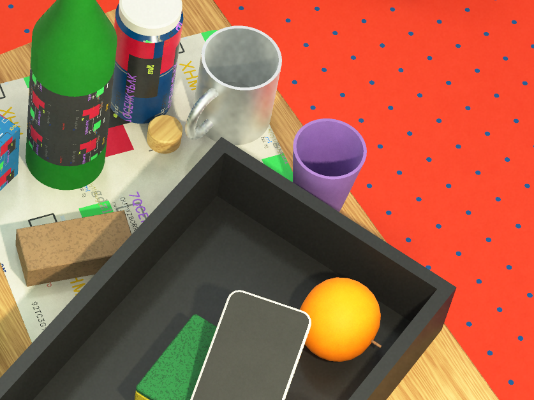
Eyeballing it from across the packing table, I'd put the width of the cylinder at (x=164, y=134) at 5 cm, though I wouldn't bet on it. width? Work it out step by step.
Depth ~ 221.6 cm
Opposite edges: (147, 132), (181, 136)
Size in pixels = sqrt((181 - 147)**2 + (136 - 132)**2) = 34 px
Focal length ~ 2320 px
Real size = depth * size in pixels / focal length = 221.6 * 34 / 2320 = 3.2 cm
